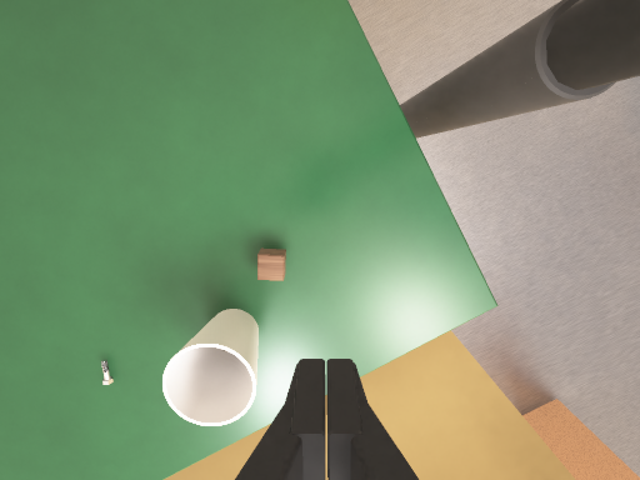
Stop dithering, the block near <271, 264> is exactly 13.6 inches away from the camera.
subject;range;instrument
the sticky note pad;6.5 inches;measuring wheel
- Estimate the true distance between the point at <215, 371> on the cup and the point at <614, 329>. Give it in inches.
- It comes to 66.9 inches.
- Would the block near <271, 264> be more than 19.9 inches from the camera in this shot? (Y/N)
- N.
